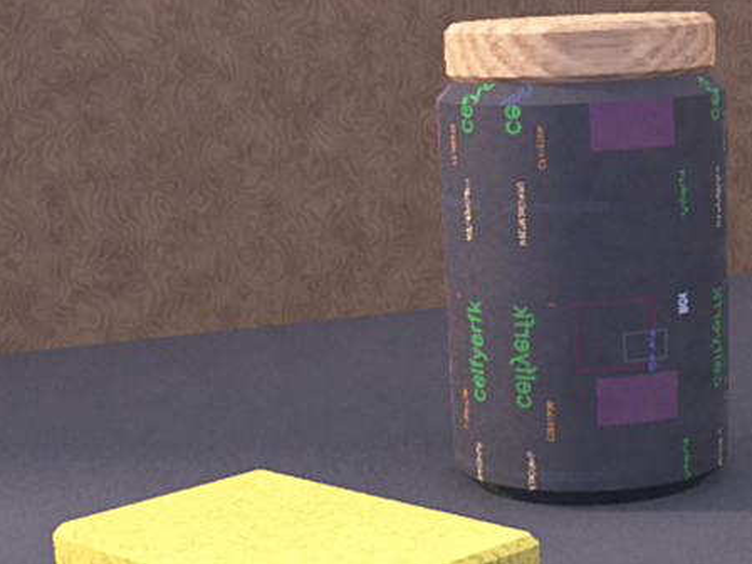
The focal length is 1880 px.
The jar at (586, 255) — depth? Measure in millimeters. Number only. 500
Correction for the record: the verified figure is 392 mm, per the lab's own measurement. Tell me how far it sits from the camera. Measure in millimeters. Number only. 392
